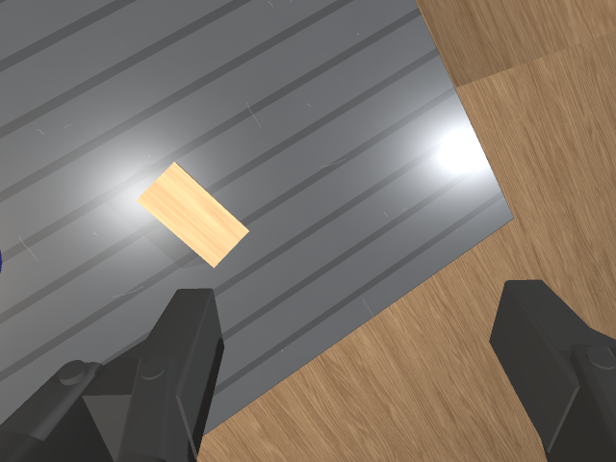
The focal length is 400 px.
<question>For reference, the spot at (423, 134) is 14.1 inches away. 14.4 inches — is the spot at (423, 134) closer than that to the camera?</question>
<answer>yes</answer>
